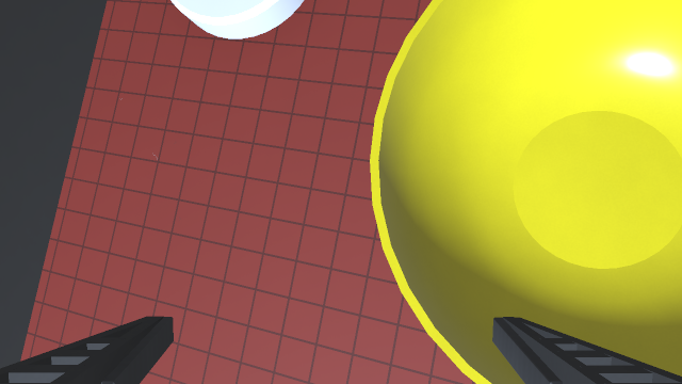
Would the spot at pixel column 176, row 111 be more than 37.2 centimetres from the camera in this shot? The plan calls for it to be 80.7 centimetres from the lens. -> No
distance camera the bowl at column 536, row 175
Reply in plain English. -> Approximately 21.3 centimetres.
